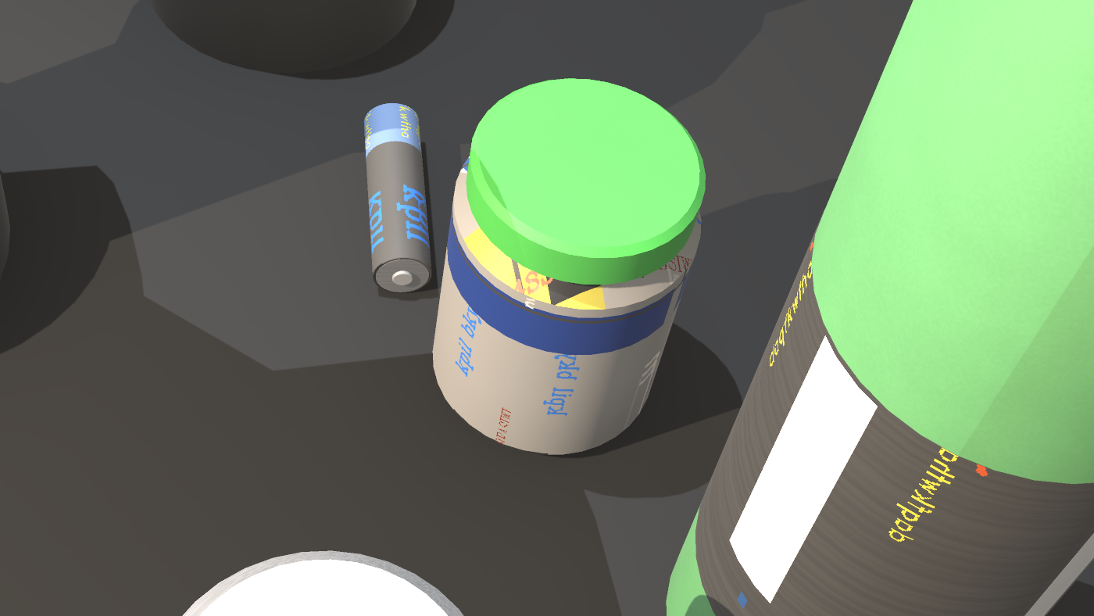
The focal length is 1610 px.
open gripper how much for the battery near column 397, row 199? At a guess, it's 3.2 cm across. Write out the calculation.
Distance from the camera ≈ 50.9 cm
Edges: (368, 200), (424, 195)
Size in the image = √((424 - 368)² + (200 - 195)²) = 56 px
Physical size = distance from the camera × size in the image / focal length = 50.9 × 56 / 1610 = 1.8 cm
